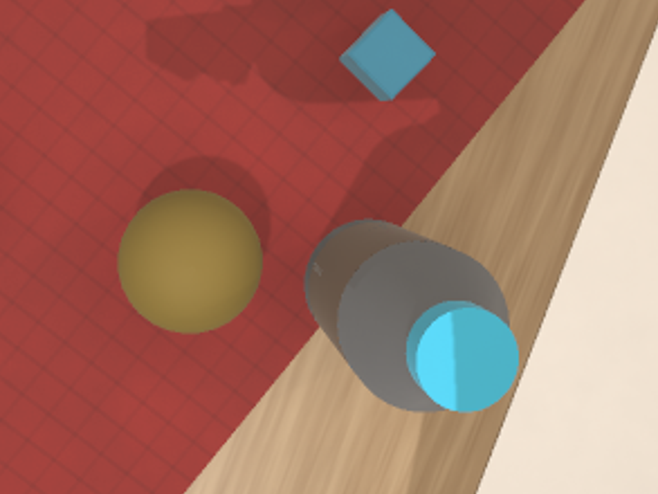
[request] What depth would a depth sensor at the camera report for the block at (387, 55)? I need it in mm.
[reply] 410 mm
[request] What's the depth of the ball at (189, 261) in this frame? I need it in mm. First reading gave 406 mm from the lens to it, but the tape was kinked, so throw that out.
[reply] 376 mm
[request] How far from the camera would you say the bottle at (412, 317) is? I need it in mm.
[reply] 311 mm
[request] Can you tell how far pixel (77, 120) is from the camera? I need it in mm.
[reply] 420 mm
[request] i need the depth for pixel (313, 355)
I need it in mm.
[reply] 445 mm
